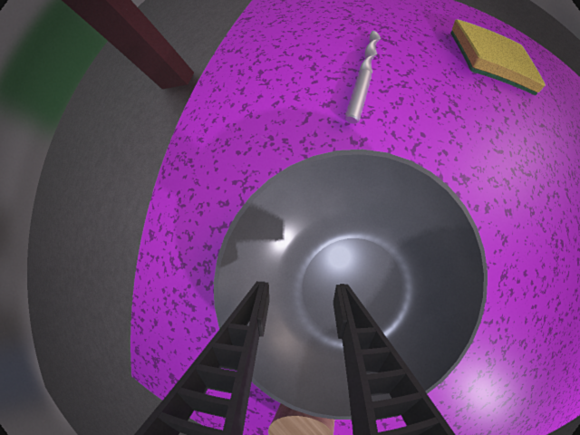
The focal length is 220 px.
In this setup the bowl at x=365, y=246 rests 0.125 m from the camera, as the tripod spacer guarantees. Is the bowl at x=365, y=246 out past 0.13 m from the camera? No.
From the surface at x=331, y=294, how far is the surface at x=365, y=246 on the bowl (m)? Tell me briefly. Straight line: 0.035 m.
